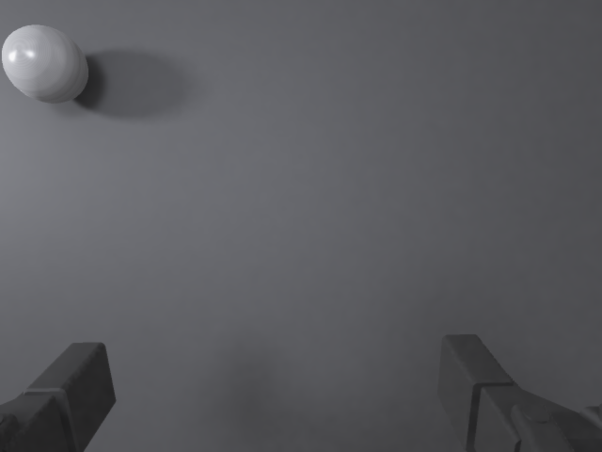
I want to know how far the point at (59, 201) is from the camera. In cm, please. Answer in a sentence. It's 23.2 cm away.
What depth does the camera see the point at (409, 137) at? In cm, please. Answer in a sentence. The point at (409, 137) sits about 21.8 cm away.
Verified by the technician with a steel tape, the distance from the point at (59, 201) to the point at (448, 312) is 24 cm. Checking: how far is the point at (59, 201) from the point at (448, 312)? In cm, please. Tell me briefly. According to the information above, 24 cm.
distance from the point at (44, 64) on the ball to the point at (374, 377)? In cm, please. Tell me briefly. 24.5 cm
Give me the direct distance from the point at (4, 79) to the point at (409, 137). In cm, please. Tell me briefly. Straight line: 25.1 cm.
